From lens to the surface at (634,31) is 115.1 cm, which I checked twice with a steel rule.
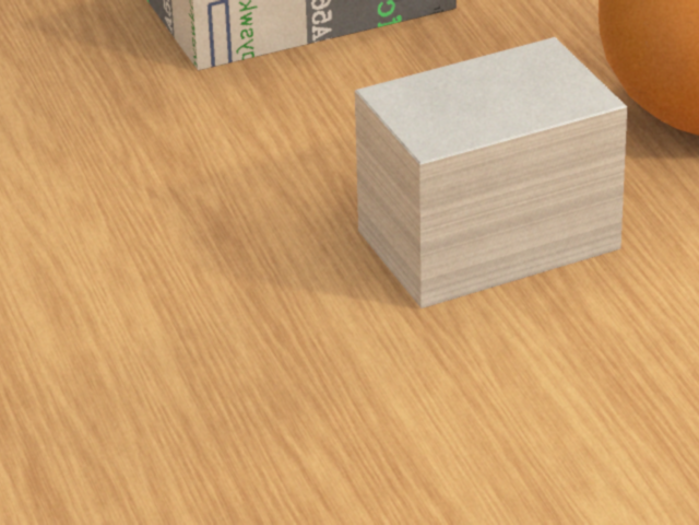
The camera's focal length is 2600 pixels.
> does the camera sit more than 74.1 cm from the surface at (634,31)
yes
